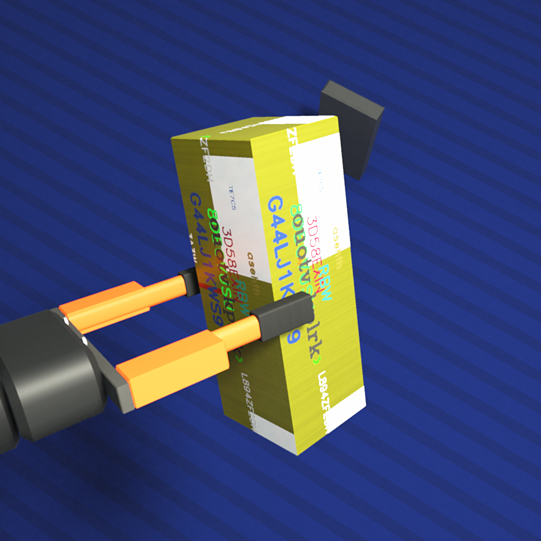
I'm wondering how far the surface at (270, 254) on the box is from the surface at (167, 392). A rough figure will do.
approximately 0.09 m

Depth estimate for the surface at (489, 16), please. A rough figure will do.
approximately 1.56 m

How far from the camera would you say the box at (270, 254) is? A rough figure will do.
approximately 0.32 m

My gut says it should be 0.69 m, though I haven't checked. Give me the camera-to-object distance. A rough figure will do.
approximately 0.32 m

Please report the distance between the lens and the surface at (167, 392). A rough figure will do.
approximately 0.28 m

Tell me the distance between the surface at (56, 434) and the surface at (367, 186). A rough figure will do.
approximately 0.87 m

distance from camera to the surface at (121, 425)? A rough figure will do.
approximately 1.25 m

